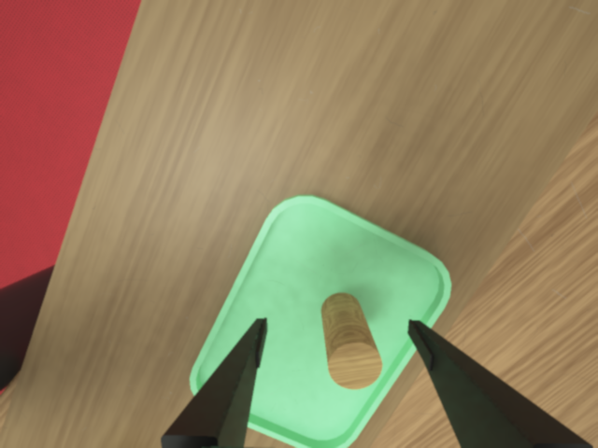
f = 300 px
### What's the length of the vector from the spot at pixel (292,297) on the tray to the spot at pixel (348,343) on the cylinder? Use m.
The direct distance between the spot at pixel (292,297) on the tray and the spot at pixel (348,343) on the cylinder works out to 0.076m.

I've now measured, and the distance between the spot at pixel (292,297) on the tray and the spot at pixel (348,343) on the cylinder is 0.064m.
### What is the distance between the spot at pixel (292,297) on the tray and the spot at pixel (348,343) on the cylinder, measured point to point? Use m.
A straight line from the spot at pixel (292,297) on the tray to the spot at pixel (348,343) on the cylinder would be 0.064m long.

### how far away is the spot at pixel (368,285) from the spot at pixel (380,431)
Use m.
The distance from the spot at pixel (380,431) to the spot at pixel (368,285) is 0.126m.

